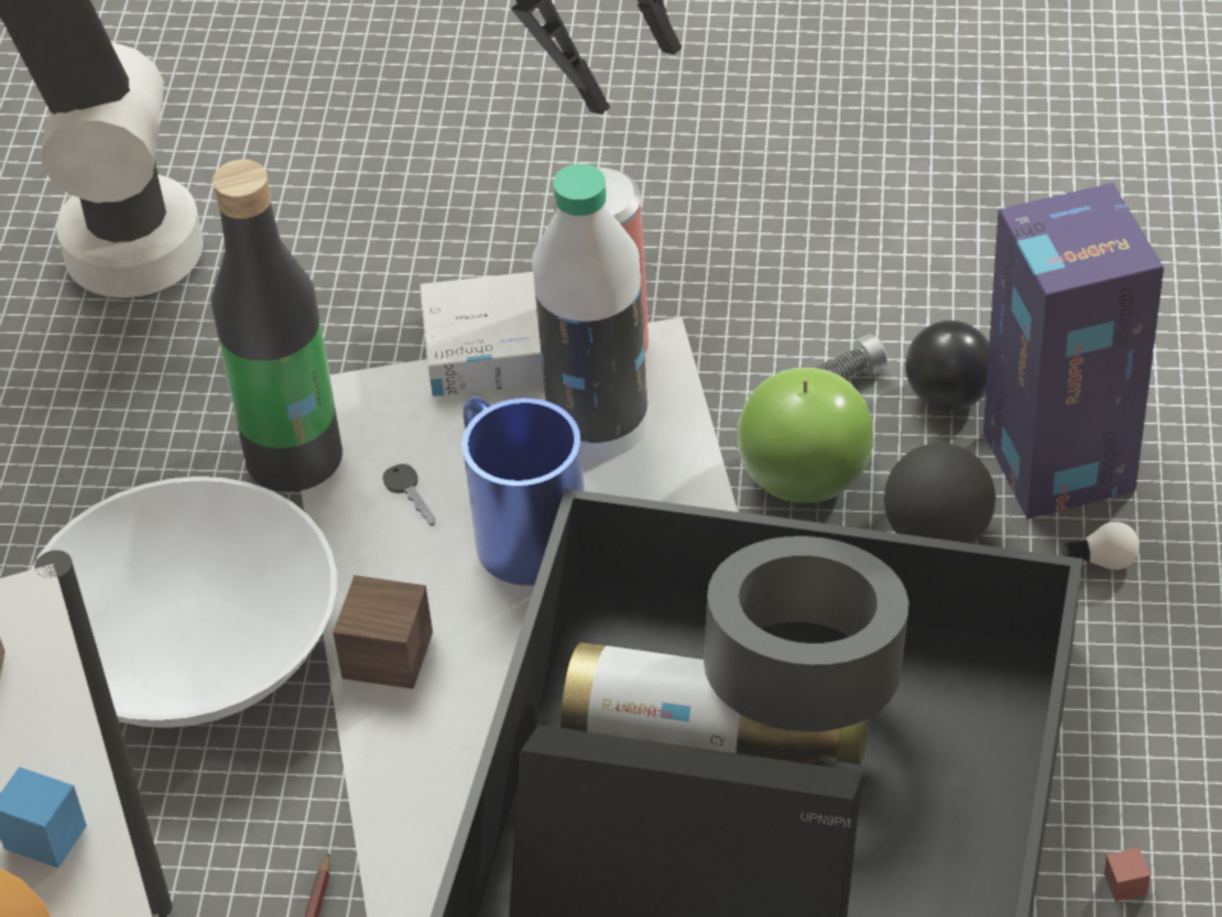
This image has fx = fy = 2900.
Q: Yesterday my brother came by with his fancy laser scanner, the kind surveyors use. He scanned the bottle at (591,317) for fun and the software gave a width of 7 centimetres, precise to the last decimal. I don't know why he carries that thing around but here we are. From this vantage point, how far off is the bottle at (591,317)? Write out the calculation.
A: True span ≈ 7.0 cm (from the question)
Opposite edges: (537, 315), (641, 308)
Span in the image = √((641 - 537)² + (315 - 308)²) = 104 px
Distance = focal length · true span / span in the image = 2900 · 7.0 / 104 = 195.2 cm
